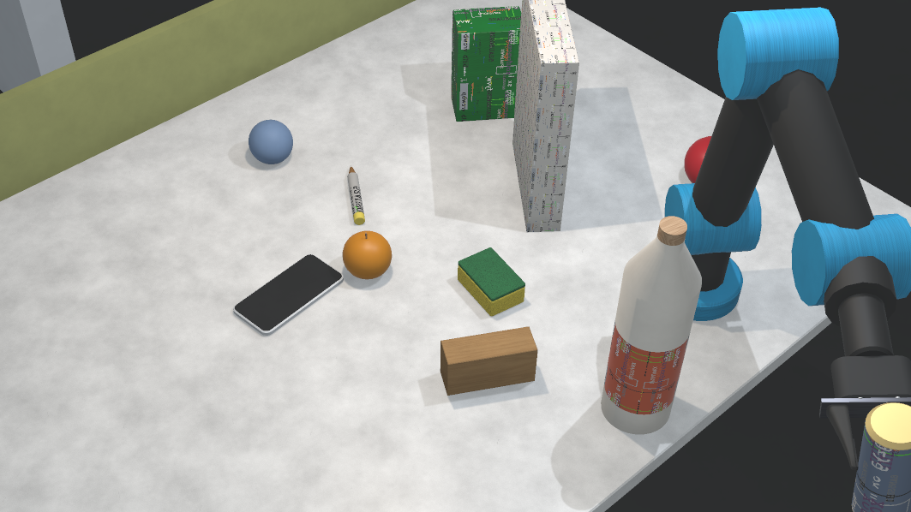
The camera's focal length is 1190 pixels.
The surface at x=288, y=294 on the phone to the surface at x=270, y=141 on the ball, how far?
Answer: 278 millimeters
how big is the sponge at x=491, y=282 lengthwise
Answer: 93 millimeters
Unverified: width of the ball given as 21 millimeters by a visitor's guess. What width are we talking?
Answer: 64 millimeters
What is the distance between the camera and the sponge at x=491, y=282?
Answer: 1604 millimeters
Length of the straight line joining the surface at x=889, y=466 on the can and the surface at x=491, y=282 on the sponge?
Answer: 673 millimeters
